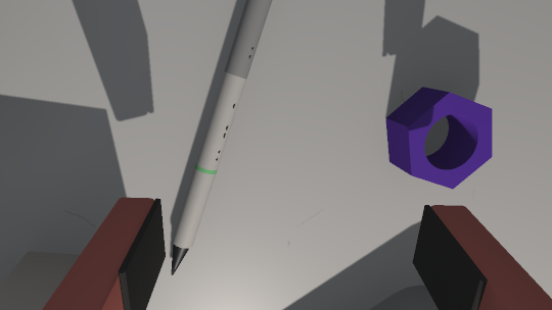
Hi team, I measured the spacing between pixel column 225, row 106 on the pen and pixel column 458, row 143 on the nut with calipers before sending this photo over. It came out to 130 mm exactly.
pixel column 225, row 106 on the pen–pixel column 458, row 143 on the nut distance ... 130 mm
